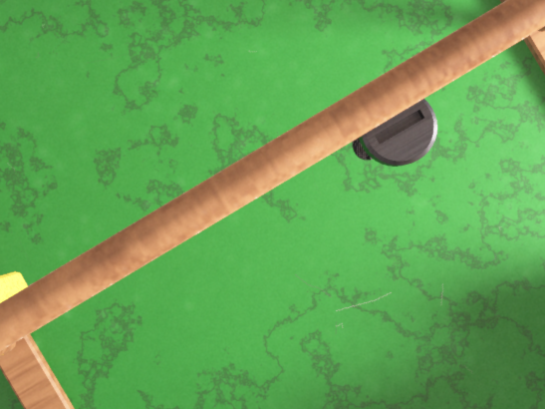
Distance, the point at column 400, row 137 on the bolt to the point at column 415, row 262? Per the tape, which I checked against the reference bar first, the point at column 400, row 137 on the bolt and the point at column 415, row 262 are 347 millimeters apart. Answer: 347 millimeters
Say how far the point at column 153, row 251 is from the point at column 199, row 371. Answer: 395 millimeters
